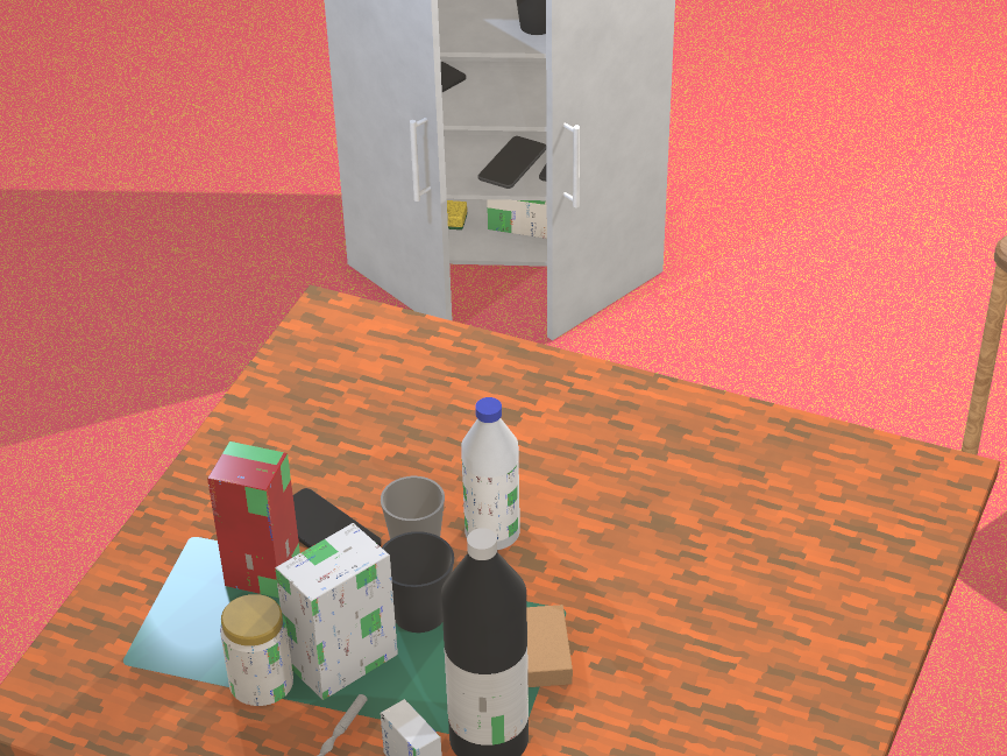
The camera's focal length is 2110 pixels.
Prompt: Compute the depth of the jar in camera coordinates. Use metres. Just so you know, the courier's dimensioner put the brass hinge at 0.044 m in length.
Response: 2.3 m

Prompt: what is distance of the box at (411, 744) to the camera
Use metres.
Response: 2.2 m

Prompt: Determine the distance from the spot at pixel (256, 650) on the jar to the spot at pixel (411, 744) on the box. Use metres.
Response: 0.2 m

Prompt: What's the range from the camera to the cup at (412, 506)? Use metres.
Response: 2.5 m

